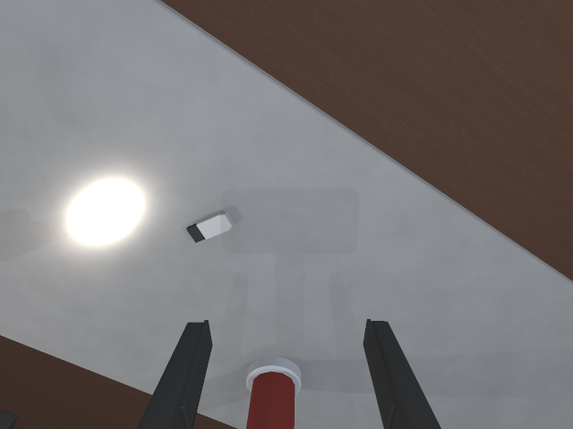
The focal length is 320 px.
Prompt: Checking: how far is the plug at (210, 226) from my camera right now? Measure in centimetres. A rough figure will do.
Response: Maybe 40 cm.

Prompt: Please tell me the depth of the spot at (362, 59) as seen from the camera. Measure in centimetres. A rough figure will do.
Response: Roughly 108 cm from the viewpoint.

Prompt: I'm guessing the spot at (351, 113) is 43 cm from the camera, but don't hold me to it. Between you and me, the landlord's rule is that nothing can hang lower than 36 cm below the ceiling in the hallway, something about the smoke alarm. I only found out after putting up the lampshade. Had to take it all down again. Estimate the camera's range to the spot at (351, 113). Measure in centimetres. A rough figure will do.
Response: 116 cm.

